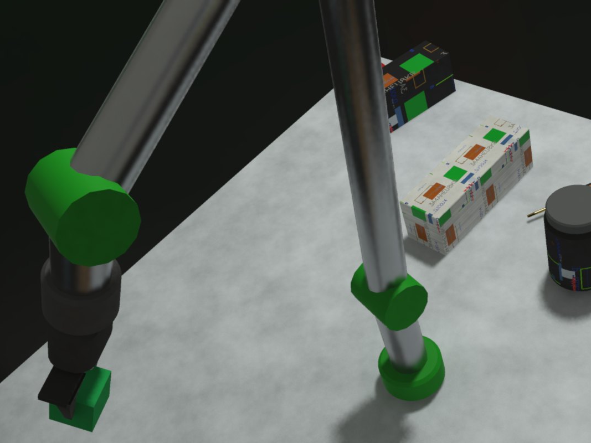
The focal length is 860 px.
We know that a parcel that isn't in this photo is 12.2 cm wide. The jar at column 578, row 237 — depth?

96.1 cm

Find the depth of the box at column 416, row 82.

130.9 cm

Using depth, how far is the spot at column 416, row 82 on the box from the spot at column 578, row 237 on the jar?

43.8 cm

